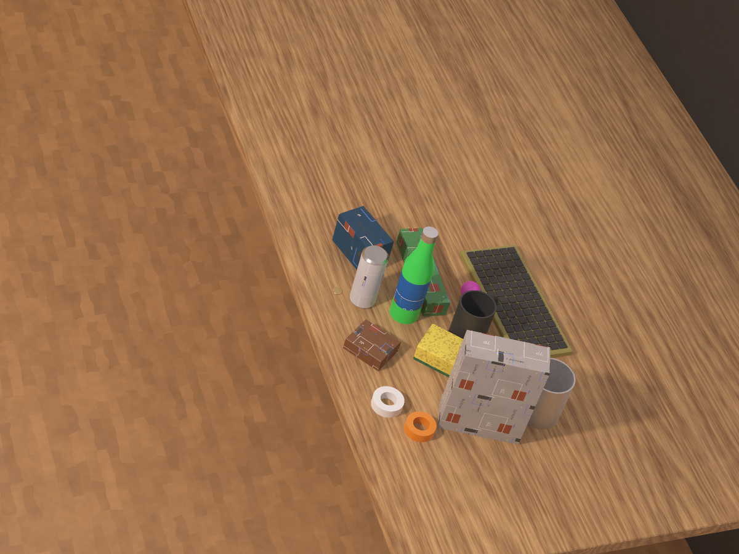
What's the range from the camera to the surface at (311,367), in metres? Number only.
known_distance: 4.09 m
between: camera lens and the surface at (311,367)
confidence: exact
4.09
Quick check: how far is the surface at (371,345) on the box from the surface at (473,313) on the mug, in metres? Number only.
0.24
